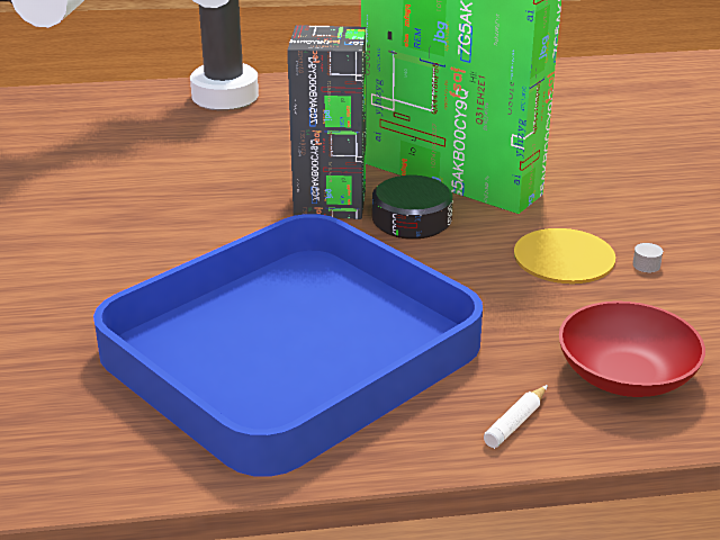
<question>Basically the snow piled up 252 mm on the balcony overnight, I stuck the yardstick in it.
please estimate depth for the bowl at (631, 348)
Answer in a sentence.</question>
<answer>Along the camera's viewing axis, the bowl at (631, 348) is 1019 mm out.</answer>
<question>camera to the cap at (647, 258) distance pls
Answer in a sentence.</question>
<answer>The camera sees the cap at (647, 258) at a depth of 1124 mm.</answer>
